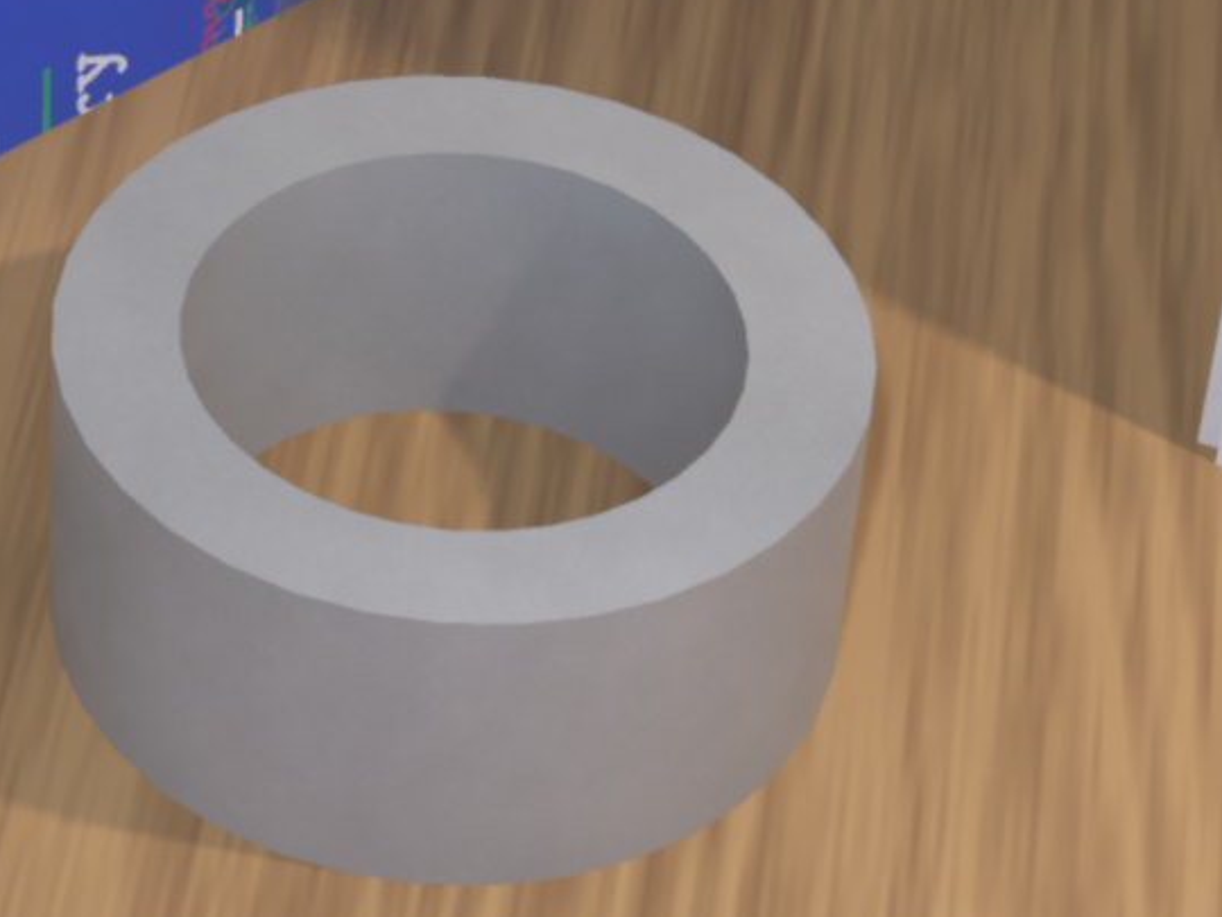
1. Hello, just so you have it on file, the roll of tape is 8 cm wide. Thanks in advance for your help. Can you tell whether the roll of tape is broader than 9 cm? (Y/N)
N
